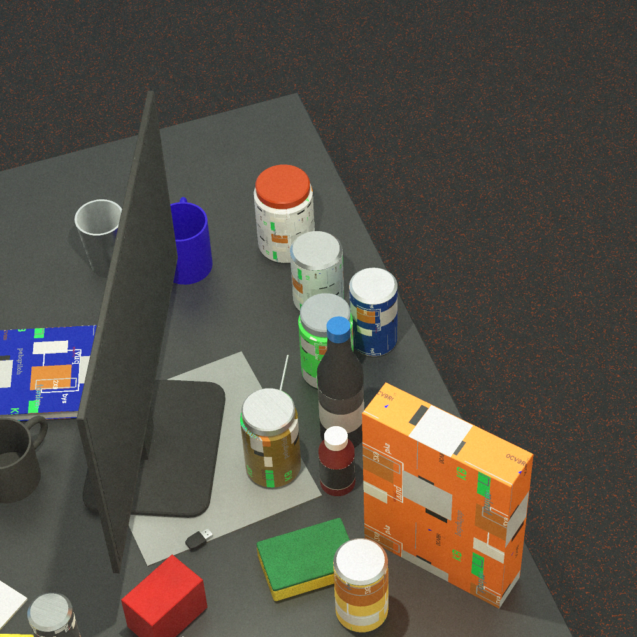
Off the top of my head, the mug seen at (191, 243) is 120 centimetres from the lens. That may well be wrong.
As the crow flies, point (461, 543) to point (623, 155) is 206 centimetres.
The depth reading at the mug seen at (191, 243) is 244 centimetres.
